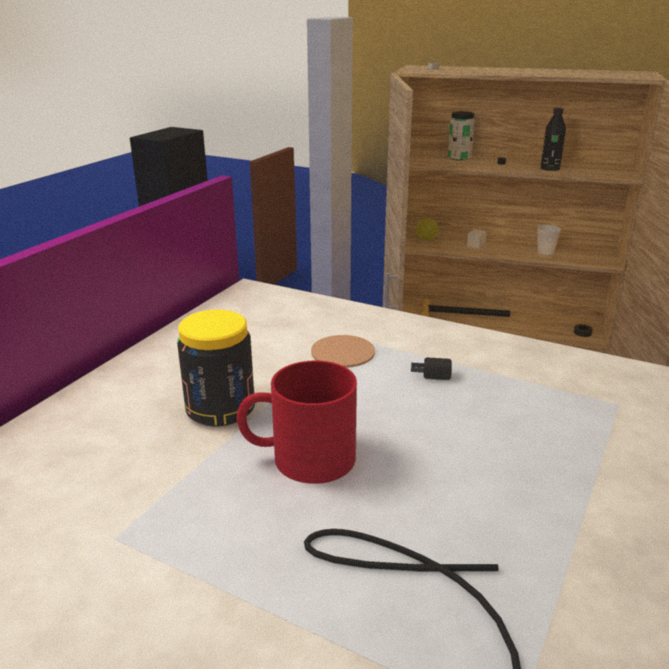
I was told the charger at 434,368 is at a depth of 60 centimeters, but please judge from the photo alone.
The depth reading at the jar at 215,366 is 74 centimeters.
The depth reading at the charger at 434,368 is 86 centimeters.
